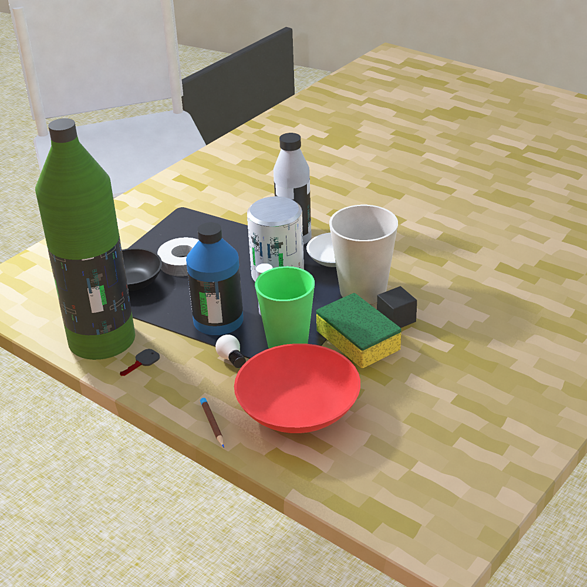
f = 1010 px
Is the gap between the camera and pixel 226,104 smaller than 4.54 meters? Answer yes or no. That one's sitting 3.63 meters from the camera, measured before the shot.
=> yes
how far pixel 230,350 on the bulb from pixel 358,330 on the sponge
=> 0.16 meters
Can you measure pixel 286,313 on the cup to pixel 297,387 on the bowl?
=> 0.09 meters
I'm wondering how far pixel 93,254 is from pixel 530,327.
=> 0.57 meters
